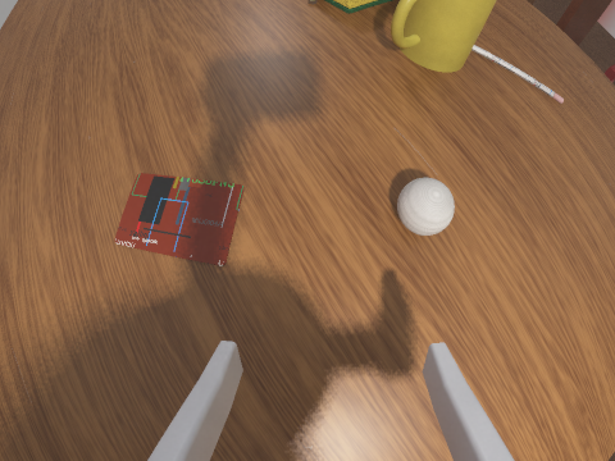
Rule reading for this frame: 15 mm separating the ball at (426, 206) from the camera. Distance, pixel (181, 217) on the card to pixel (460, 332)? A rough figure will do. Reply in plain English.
I'd say 19 centimetres.
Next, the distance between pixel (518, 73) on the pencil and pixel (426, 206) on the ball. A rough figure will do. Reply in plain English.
23 centimetres or so.
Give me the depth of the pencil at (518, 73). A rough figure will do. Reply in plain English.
That's 23 centimetres.
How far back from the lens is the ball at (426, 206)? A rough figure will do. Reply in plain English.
That 15 mm doesn't fit this picture. I'd estimate 15 centimetres.
